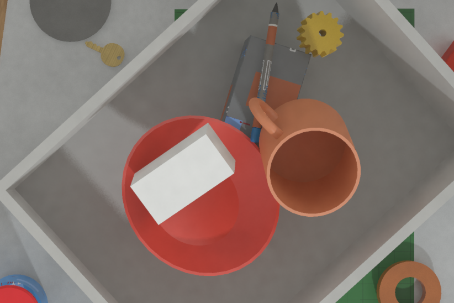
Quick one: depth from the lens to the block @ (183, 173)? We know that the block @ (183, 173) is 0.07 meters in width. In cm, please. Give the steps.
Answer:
Real size = 7.0 cm (as stated)
Edge pixels: (167, 151), (199, 196)
Size in pixels = √((199 − 167)² + (196 − 151)²) = 55 px
Focal length ≈ 1750 px
Distance from the camera = focal length × real size / size in pixels = 1750 × 7.0 / 55 = 222.7 cm
